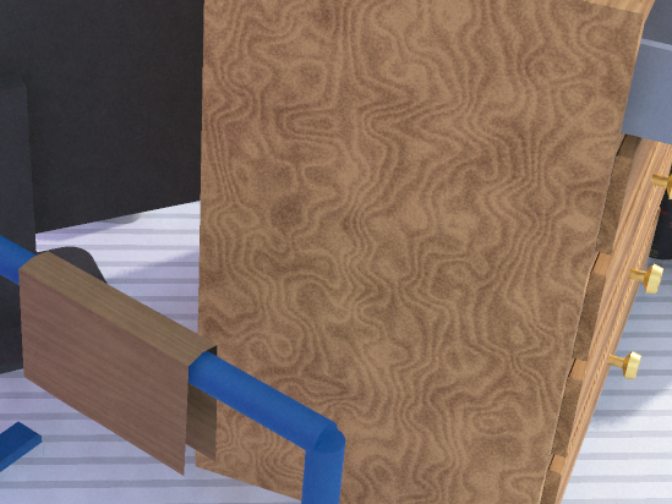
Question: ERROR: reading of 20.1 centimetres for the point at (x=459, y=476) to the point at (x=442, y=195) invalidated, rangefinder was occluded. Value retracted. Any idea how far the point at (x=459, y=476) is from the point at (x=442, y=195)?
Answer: approximately 27.4 centimetres

